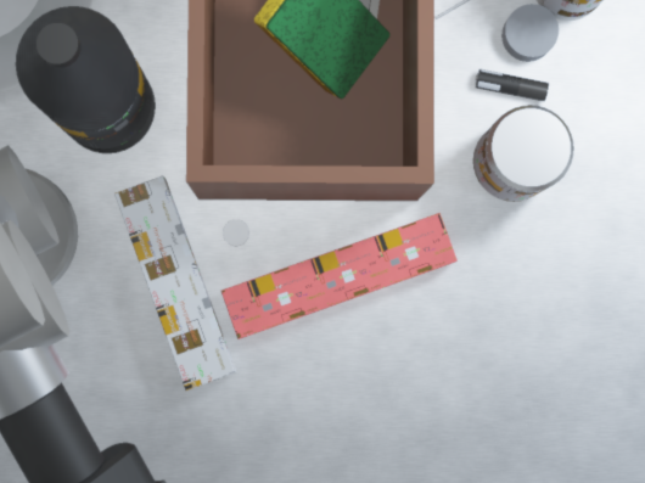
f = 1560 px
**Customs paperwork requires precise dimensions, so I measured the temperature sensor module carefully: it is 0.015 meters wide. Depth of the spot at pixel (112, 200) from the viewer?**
1.42 meters

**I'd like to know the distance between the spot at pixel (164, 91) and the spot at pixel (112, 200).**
0.11 meters

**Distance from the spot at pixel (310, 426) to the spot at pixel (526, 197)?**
0.28 meters

